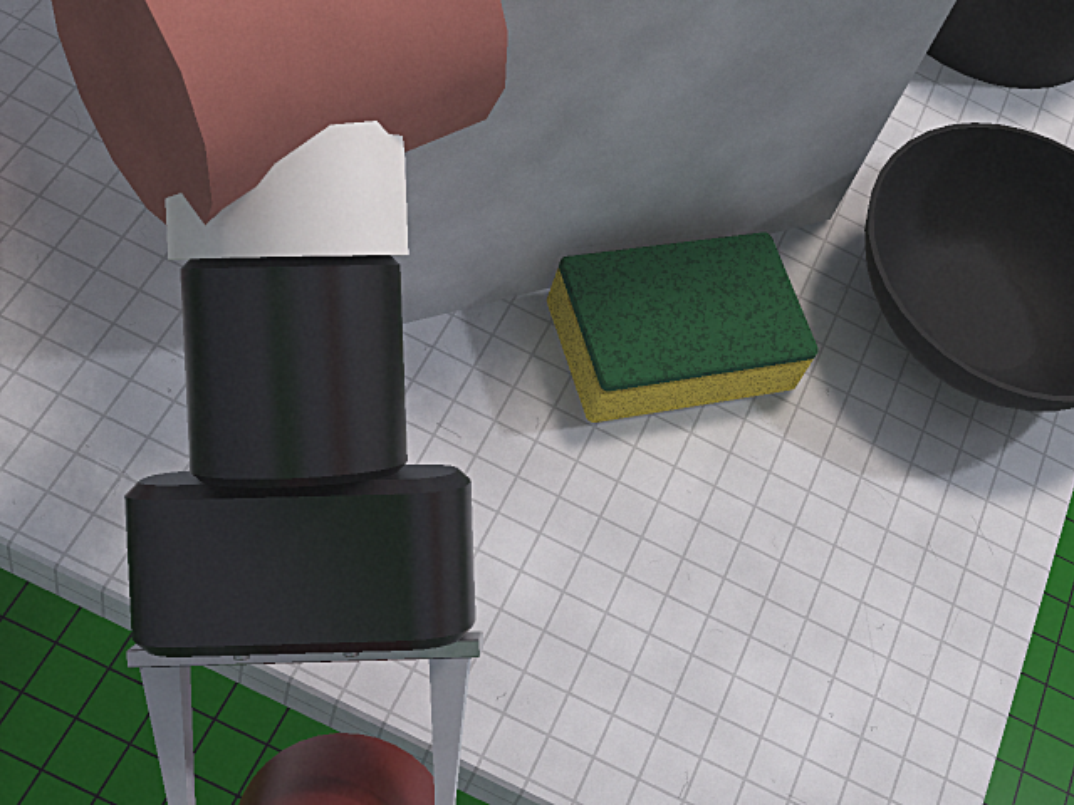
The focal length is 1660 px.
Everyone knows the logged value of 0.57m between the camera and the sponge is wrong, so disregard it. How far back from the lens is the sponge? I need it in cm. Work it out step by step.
Physical span ≈ 11.6 cm
Opposite edges: (561, 342), (797, 303)
Span in pixels = √((797 − 561)² + (342 − 303)²) = 239 px
Distance = focal length × physical span ÷ span in pixels = 1660 × 11.6 ÷ 239 = 80.6 cm
